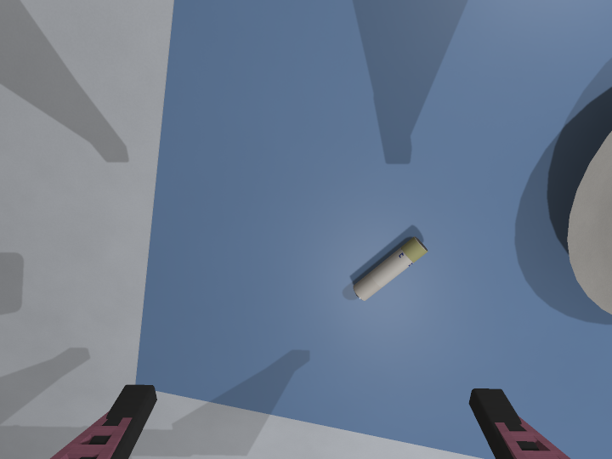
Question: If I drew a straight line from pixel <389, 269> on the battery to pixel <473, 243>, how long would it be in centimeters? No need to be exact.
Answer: about 5 centimeters

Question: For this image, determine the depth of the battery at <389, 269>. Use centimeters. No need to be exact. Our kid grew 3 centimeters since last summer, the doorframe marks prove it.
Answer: about 19 centimeters

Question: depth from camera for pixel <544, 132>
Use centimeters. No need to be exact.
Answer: about 17 centimeters

